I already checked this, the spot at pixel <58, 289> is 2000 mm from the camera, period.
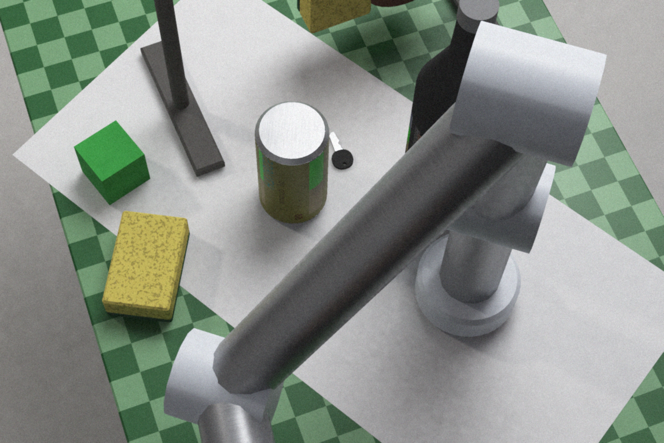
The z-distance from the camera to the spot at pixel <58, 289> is 2000 mm.
